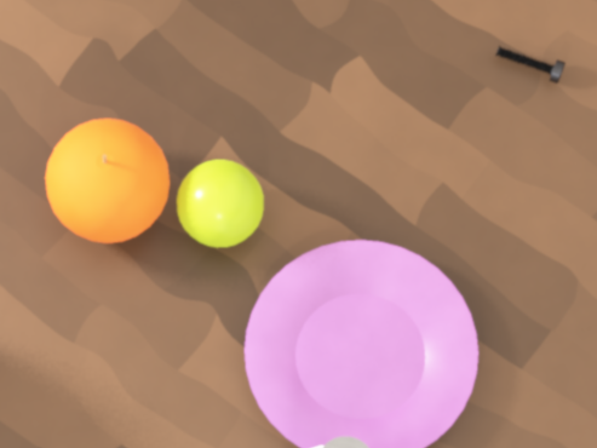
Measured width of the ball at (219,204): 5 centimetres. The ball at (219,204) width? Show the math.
Real span ≈ 5.0 cm (as stated)
So the width is 5.0 cm.
